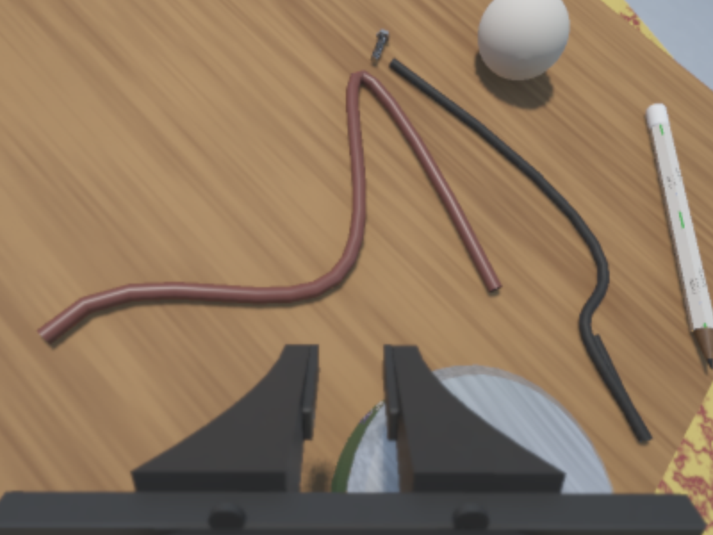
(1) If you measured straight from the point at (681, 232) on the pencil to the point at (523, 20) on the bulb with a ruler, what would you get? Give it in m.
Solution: About 0.126 m.
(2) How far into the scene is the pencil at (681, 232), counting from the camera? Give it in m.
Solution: About 0.242 m.
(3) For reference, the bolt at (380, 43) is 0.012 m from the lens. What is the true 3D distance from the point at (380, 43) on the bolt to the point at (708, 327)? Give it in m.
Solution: About 0.2 m.
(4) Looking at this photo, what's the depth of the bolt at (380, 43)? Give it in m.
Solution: 0.012 m can't be right. It looks like about 0.253 m.
